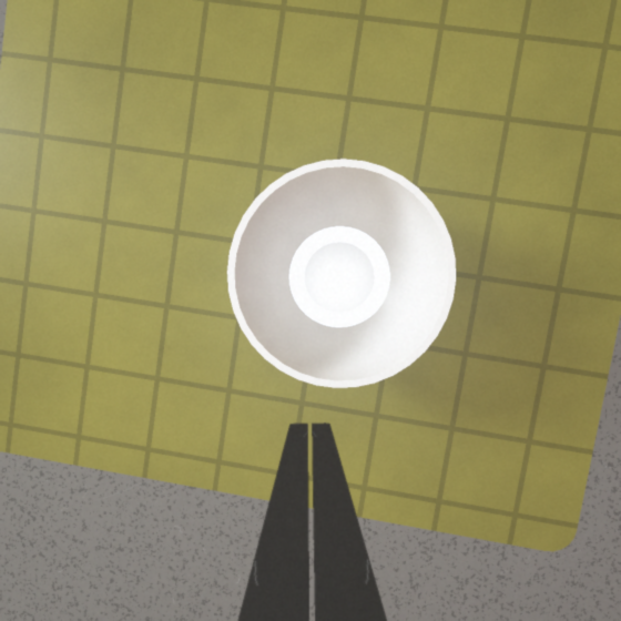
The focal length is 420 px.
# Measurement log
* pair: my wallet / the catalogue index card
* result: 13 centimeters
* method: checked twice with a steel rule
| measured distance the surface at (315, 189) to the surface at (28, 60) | 17 centimeters |
